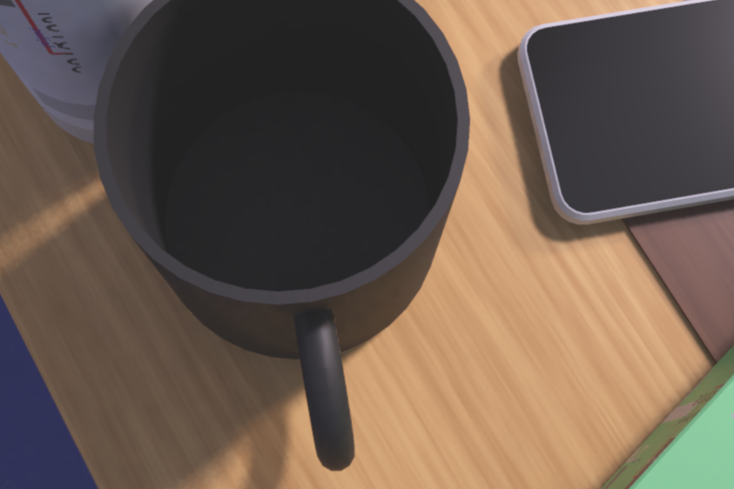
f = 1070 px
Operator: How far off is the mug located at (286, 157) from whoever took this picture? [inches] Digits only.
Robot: 13.6
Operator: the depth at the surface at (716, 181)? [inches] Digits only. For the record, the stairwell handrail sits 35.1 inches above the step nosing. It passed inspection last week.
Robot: 13.4
